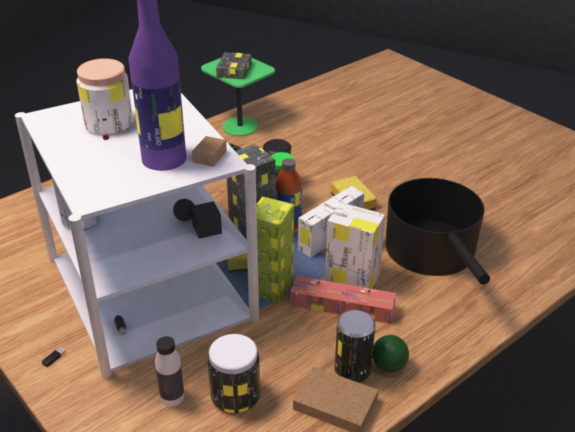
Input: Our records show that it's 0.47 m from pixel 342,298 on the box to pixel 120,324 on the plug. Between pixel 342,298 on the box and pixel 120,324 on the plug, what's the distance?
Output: 0.47 m
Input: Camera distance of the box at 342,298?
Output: 1.63 m
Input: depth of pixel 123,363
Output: 1.52 m
